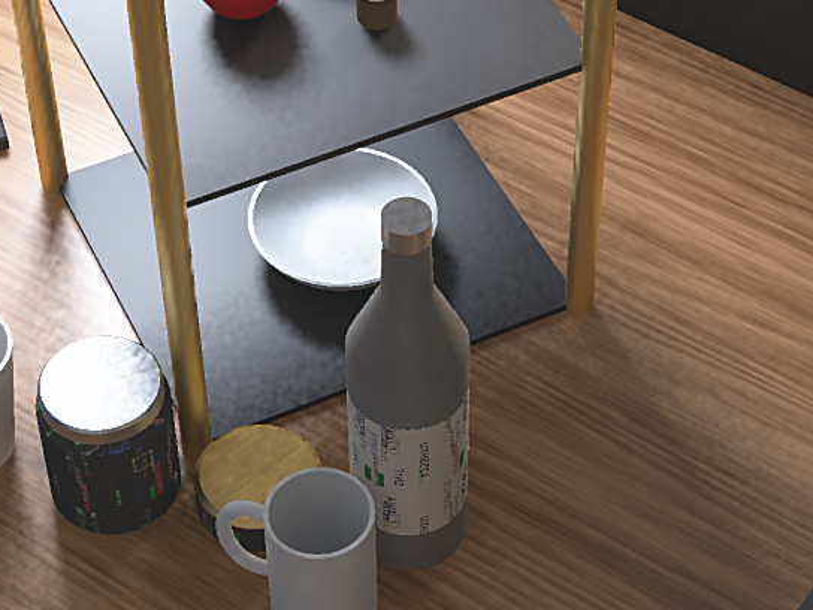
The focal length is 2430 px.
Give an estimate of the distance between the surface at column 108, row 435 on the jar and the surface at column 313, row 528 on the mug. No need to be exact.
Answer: 14 centimeters
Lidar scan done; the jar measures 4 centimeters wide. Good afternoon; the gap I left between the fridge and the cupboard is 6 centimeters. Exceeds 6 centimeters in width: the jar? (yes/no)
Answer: no
